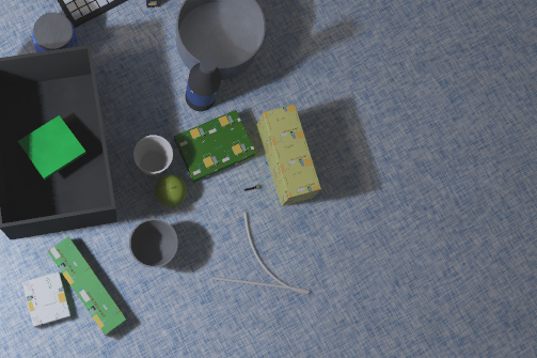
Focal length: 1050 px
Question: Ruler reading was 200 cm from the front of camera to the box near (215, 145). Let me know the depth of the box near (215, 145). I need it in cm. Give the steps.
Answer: Depth = 200.0 cm (your figure)
No estimate is needed, so the answer is 200.0 cm.
